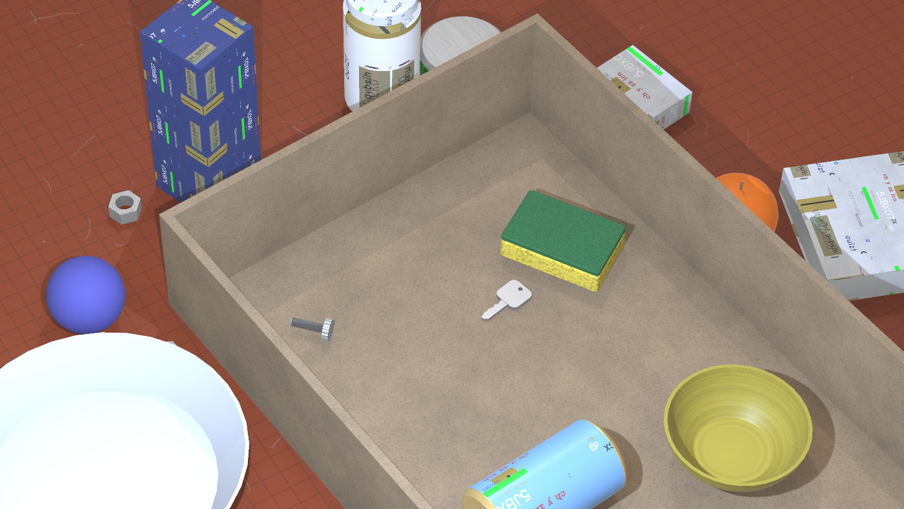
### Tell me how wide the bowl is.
0.12 m.

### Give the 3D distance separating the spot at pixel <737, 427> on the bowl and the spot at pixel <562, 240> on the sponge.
0.23 m.

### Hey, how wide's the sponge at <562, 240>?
0.07 m.

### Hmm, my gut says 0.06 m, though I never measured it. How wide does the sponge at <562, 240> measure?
0.07 m.

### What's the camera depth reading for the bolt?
2.05 m.

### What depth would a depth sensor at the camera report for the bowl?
2 m.

